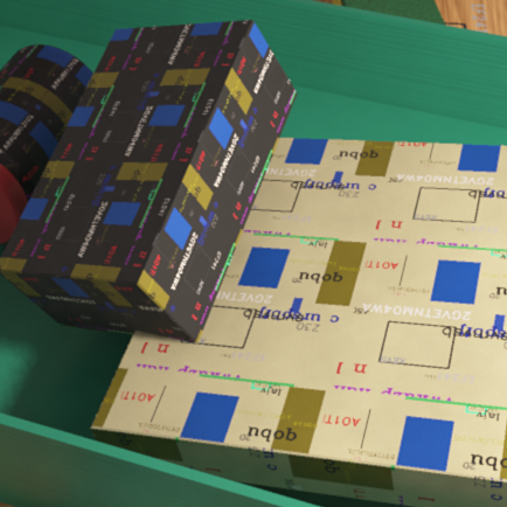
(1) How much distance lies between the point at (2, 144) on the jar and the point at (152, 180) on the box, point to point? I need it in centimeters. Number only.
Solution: 14.2
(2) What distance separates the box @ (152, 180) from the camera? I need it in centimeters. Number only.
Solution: 52.4
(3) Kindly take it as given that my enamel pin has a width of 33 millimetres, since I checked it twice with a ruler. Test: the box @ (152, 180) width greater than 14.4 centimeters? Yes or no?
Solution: No
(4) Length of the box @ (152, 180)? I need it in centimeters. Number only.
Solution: 18.2
